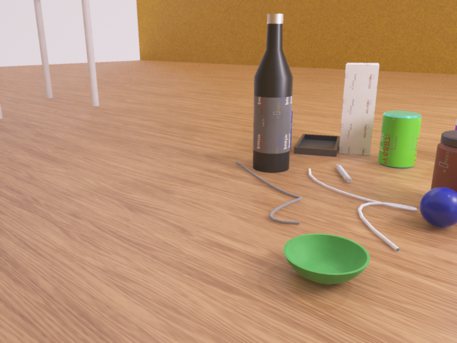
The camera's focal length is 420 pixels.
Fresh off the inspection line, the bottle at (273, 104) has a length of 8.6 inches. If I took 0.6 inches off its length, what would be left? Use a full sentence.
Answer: Going by the figure you gave, it's 8 inches.
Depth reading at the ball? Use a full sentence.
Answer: The distance between the lens and the ball is 16.2 inches.
